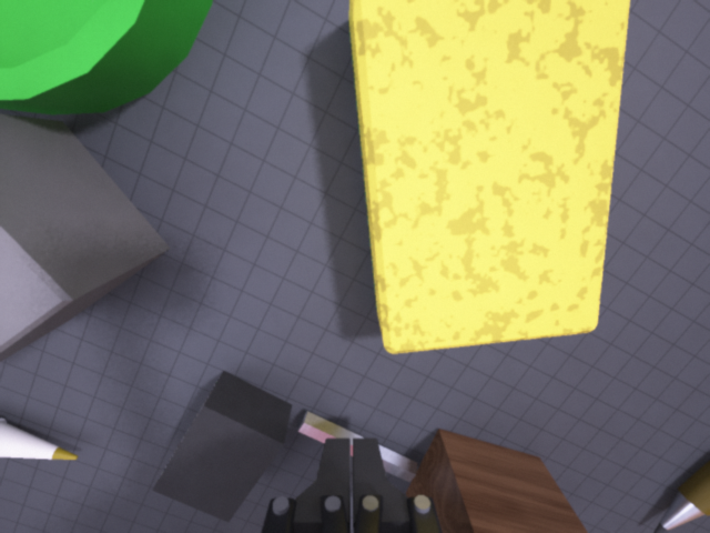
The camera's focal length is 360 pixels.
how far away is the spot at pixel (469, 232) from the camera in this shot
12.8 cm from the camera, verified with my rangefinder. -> The depth is 12.8 cm.
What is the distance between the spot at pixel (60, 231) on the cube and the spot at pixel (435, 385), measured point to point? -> I get 17.8 cm.
